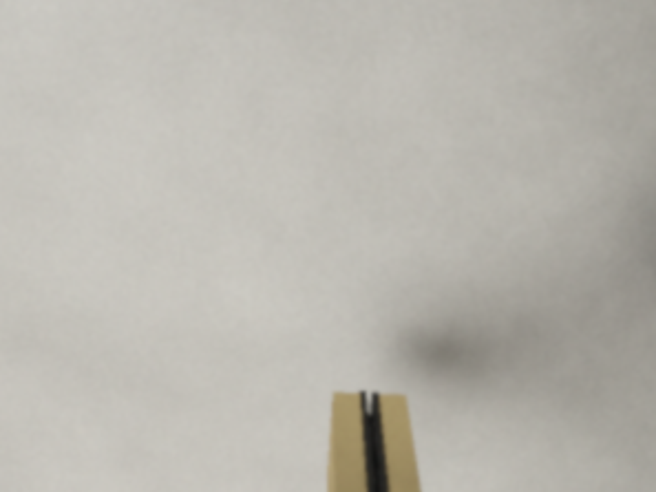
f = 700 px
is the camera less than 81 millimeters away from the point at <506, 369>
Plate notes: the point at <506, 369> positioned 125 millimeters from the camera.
no
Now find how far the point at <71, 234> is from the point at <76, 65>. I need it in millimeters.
about 29 millimeters
